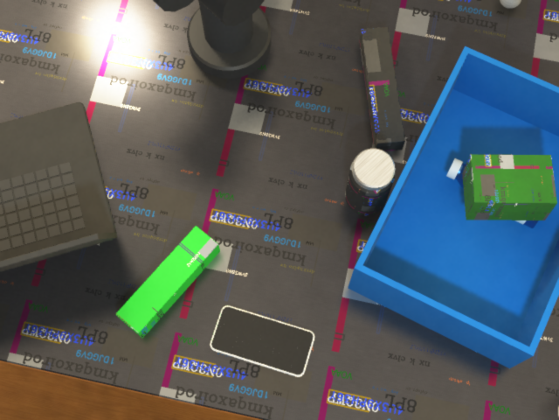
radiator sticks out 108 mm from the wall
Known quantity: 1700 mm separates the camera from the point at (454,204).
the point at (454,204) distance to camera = 1700 mm
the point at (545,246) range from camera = 1671 mm
